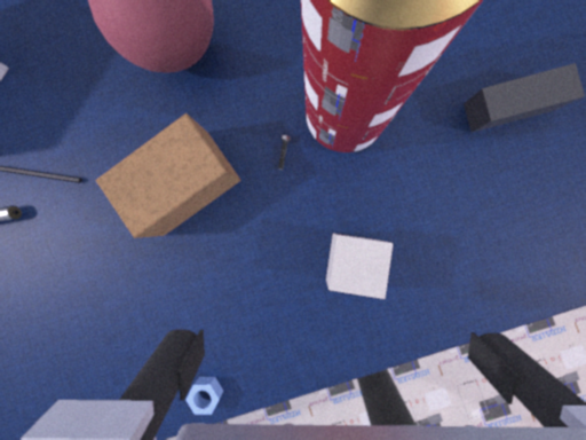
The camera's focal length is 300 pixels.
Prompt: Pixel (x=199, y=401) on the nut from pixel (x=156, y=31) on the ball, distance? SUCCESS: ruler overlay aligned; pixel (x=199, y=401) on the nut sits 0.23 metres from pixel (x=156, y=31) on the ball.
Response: 0.23 metres.

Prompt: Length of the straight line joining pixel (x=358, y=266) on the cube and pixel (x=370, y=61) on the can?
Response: 0.11 metres.

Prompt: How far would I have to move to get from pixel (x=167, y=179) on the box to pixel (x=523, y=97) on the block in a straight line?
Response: 0.22 metres.

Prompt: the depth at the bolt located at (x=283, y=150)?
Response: 0.2 metres.

